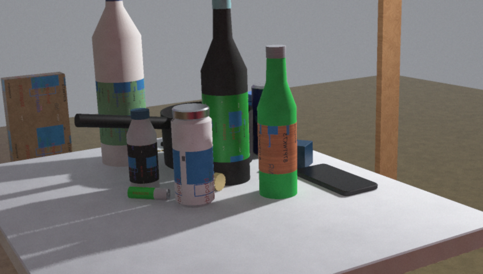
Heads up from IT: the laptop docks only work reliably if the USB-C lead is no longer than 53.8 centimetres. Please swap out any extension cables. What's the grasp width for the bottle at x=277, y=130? 5.9 centimetres
